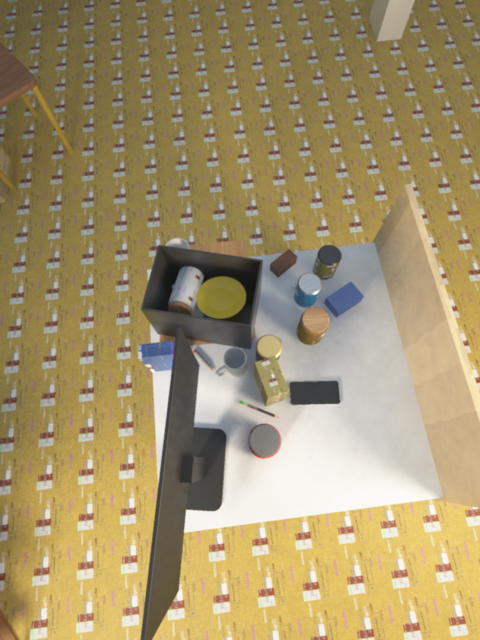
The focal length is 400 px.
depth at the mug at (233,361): 1.238 m
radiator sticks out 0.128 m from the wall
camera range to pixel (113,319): 1.946 m
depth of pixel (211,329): 1.126 m
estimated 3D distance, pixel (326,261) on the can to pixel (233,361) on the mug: 0.421 m
